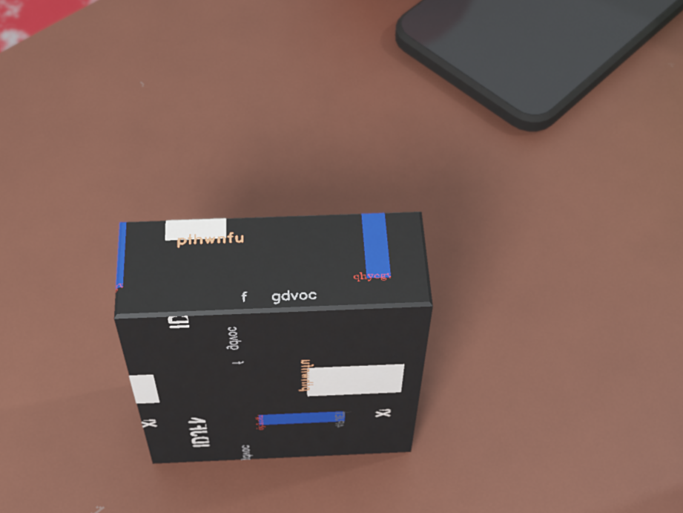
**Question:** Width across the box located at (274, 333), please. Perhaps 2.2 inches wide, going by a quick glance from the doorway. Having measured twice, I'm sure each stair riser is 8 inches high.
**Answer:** About 2.9 inches

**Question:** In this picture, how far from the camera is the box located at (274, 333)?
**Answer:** About 11.2 inches

